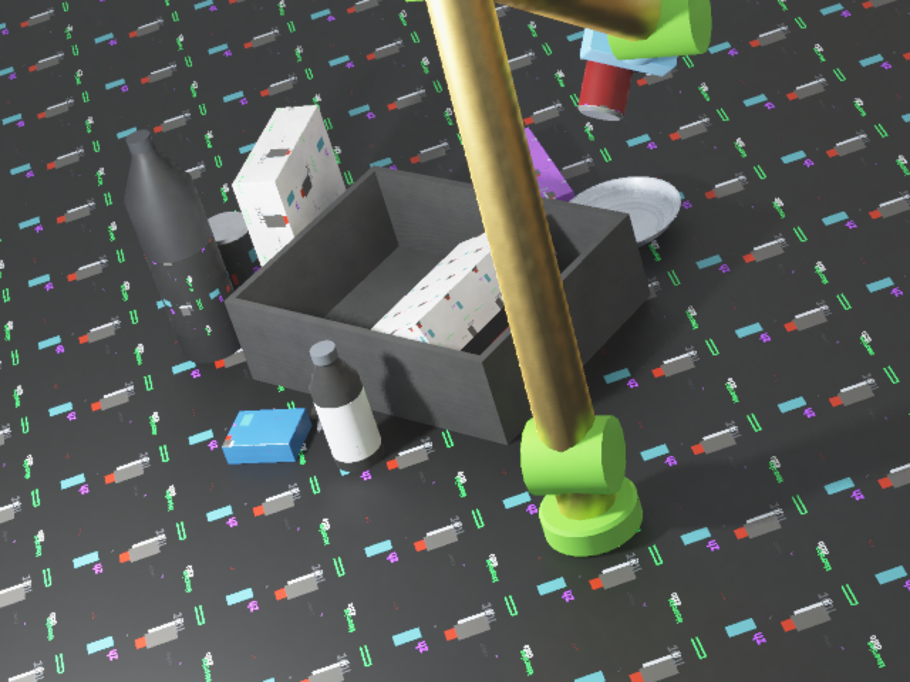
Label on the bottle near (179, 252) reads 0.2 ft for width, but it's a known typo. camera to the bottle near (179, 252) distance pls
11 ft
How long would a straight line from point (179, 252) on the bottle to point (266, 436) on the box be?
0.9 ft
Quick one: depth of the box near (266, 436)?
10.6 ft
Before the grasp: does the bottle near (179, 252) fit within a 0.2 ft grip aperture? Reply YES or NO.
NO
